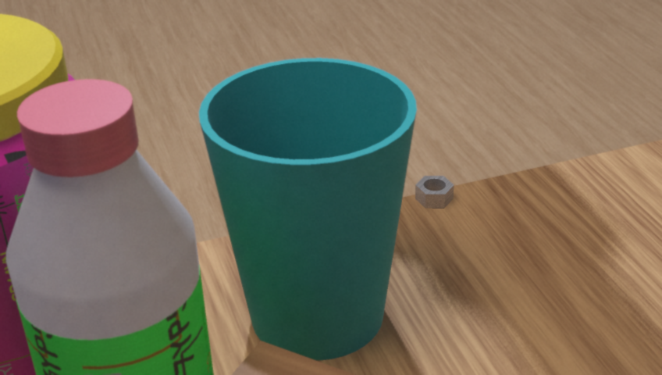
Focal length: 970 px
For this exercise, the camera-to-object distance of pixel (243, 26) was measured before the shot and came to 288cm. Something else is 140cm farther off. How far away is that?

Going by the figure you gave, it's 428cm.

